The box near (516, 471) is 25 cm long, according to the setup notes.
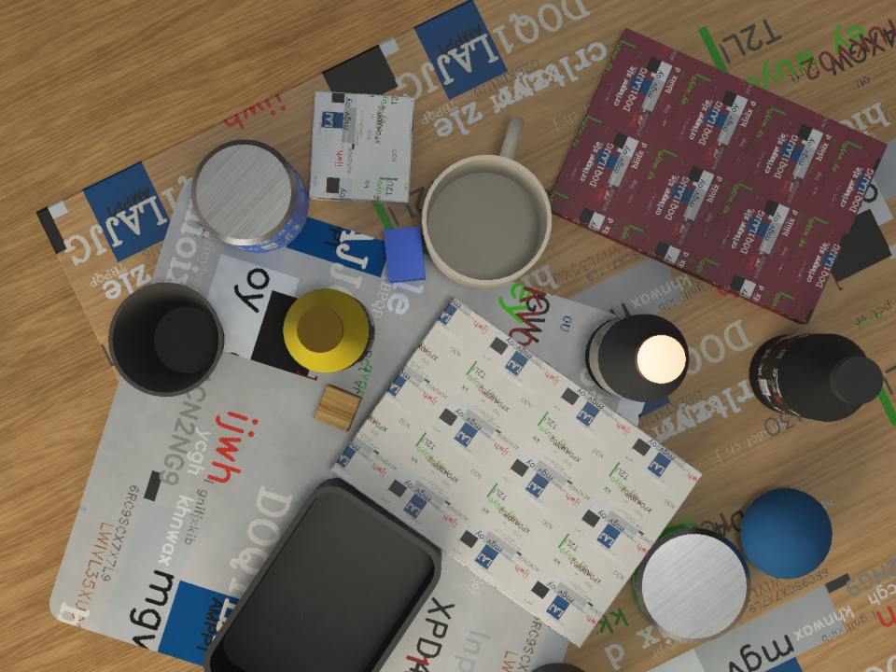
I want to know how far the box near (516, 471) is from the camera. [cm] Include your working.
Actual size = 25.0 cm (from the question)
Edge pixels: (392, 383), (641, 560)
Size in the image = √((641 - 392)² + (560 - 383)²) = 305 px
Focal length ≈ 1780 px
Depth = focal length · actual size / size in the image = 1780 · 25.0 / 305 = 145.9 cm
